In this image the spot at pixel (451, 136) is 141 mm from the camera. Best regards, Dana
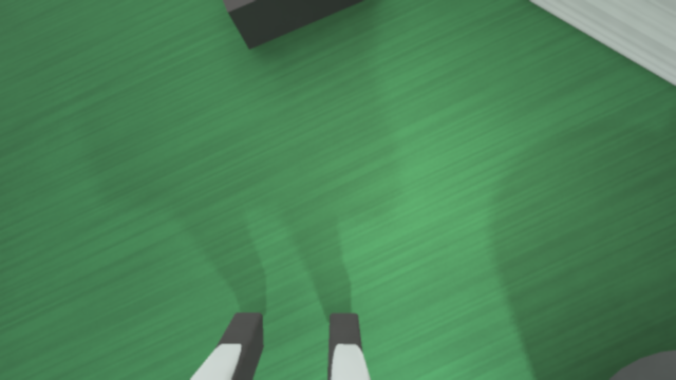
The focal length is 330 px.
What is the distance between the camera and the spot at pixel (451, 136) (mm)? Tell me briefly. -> From what you told me, 141 mm.
